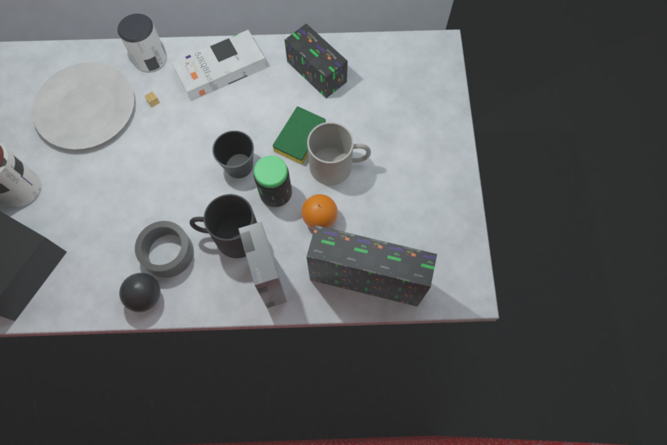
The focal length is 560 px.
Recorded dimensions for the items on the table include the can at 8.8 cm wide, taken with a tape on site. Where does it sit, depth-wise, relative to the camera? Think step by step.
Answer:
Actual size = 8.8 cm (from the question)
Opposite edges: (127, 50), (157, 34)
Size in pixels = sqrt((157 - 127)**2 + (50 - 34)**2) = 34 px
Distance = focal length * actual size / size in pixels = 560 * 8.8 / 34 = 144.9 cm
